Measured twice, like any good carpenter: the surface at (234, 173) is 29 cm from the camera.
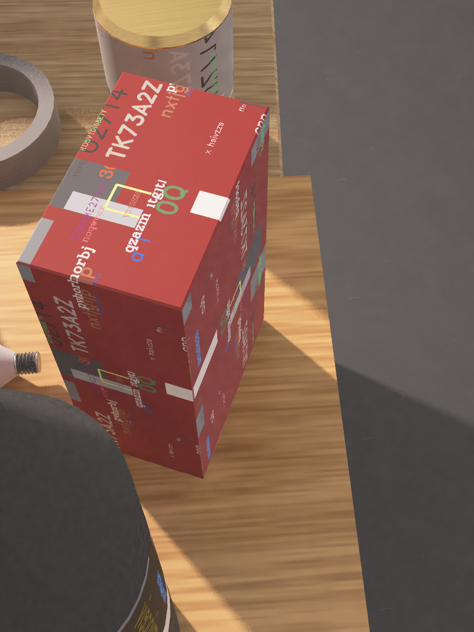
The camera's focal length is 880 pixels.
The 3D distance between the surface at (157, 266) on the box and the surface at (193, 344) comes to 3.4 cm.
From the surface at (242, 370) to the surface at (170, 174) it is 14.3 cm.
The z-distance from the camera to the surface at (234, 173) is 29 cm.
